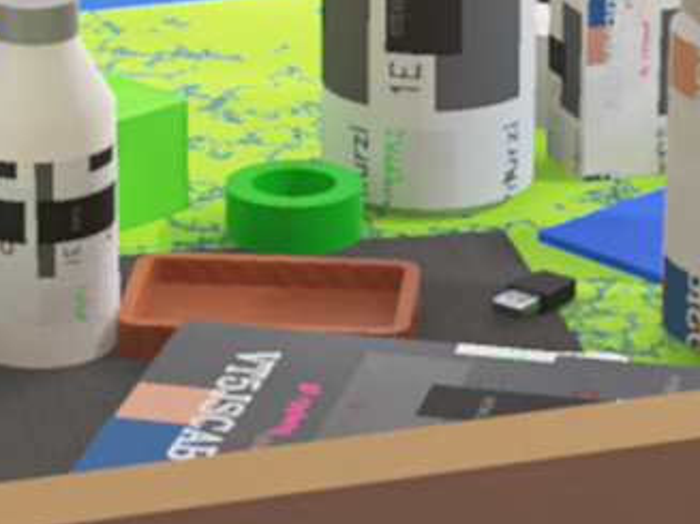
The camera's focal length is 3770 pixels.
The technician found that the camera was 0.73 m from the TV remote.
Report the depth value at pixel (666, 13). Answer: 1.44 m
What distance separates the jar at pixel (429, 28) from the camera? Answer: 1.39 m
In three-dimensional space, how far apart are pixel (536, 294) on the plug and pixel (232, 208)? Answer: 0.13 m
